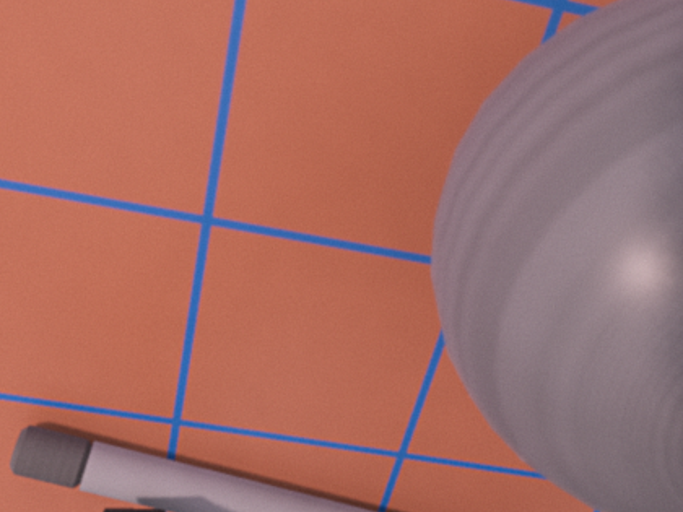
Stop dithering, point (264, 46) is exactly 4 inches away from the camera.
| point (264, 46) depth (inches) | 4 |
